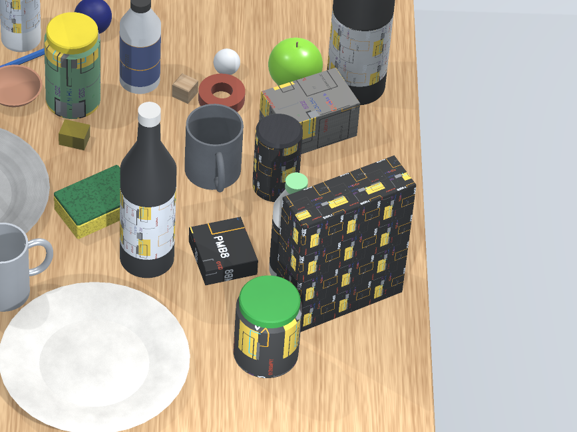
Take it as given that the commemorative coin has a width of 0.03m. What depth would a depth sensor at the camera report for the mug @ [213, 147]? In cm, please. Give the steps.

Physical size ≈ 8.0 cm
Edge pixels: (185, 146), (241, 148)
Apparent size = √((241 - 185)² + (148 - 146)²) = 56 px
Focal length ≈ 2610 px
Distance = focal length · physical size / apparent size = 2610 · 8.0 / 56 = 372.9 cm
